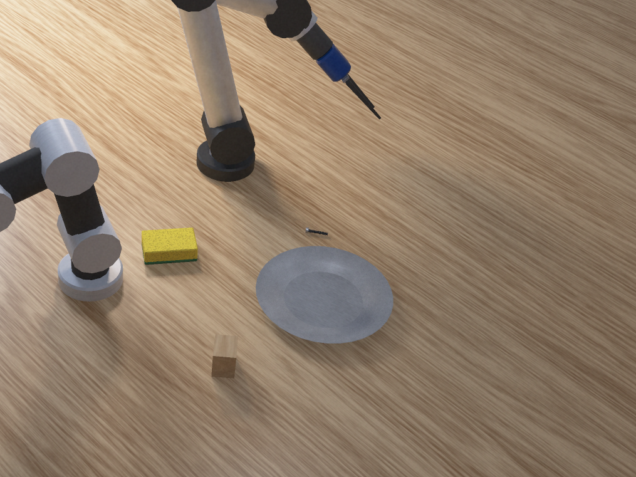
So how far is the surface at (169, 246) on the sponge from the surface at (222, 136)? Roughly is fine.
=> 0.3 meters
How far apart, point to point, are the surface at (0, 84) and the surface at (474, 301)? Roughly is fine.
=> 1.2 meters
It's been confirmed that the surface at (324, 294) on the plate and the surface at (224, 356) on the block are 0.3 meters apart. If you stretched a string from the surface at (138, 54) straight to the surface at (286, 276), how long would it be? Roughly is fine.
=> 0.9 meters
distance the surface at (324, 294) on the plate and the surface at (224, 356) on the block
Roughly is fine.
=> 0.3 meters
